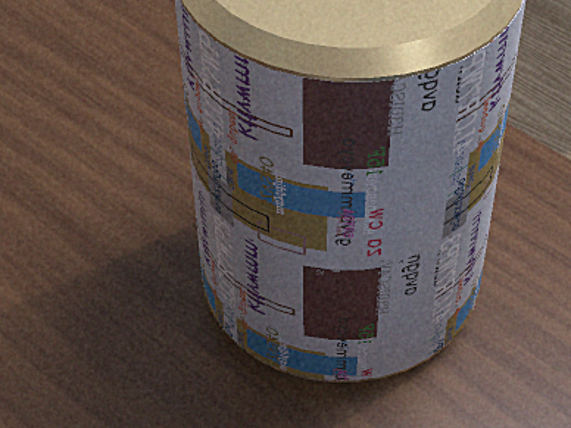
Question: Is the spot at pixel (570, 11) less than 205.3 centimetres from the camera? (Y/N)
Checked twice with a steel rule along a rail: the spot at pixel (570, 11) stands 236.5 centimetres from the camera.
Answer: N

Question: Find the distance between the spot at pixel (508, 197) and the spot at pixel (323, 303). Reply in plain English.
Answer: Straight line: 12.6 centimetres.

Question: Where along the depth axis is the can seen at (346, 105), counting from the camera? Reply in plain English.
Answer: Depth: 33.5 centimetres.

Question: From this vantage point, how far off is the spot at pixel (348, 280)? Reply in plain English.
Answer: Depth: 39.2 centimetres.

